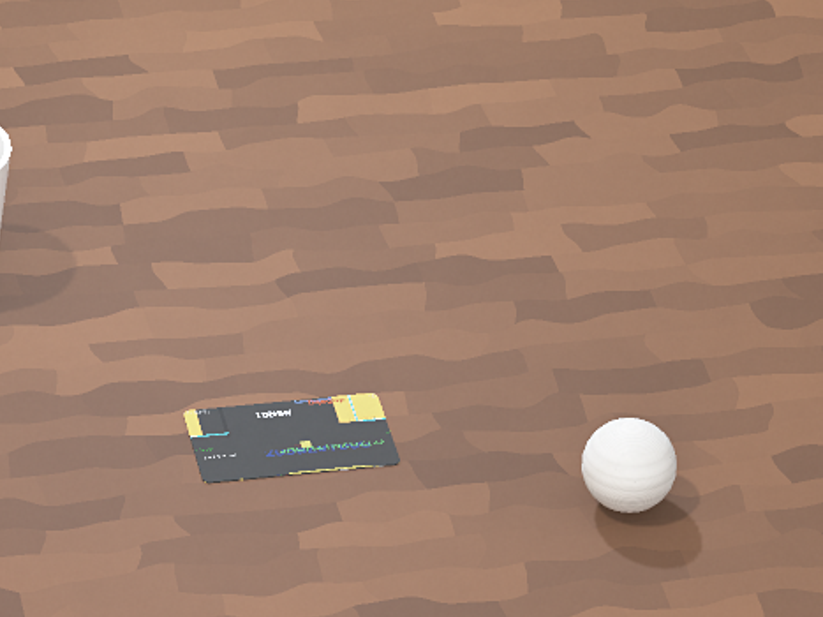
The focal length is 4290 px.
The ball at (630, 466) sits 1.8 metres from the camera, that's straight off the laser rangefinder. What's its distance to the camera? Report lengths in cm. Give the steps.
Distance = 180.0 cm, as given
So the depth is 180.0 cm.
